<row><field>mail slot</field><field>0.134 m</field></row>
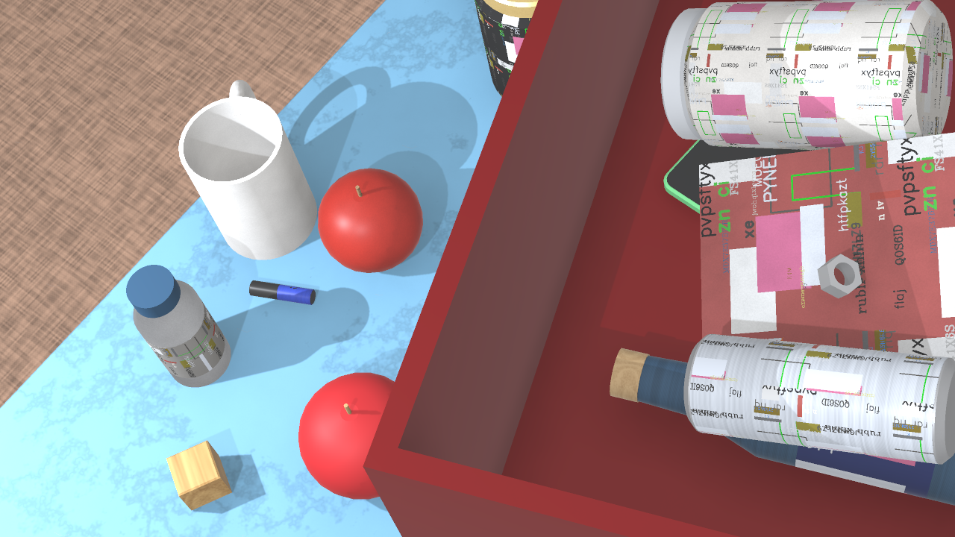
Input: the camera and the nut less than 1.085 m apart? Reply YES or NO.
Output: YES
